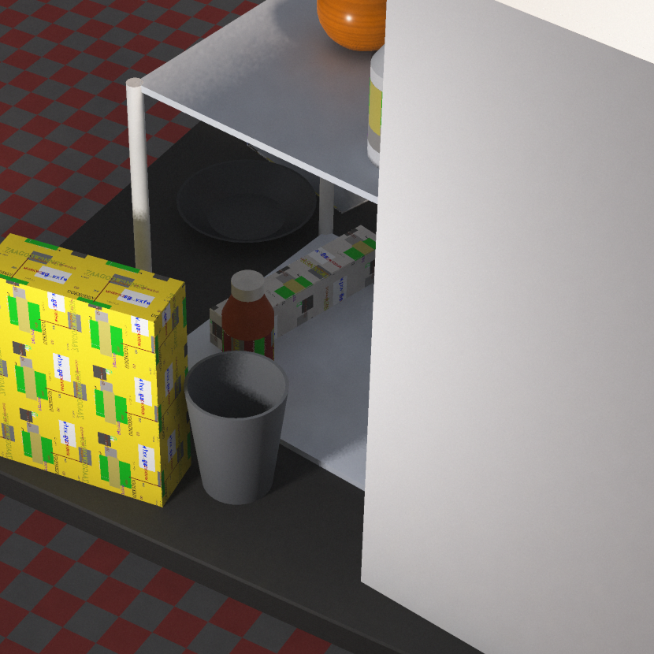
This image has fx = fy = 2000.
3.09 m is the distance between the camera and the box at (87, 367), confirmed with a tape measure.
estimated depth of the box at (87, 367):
3.09 m
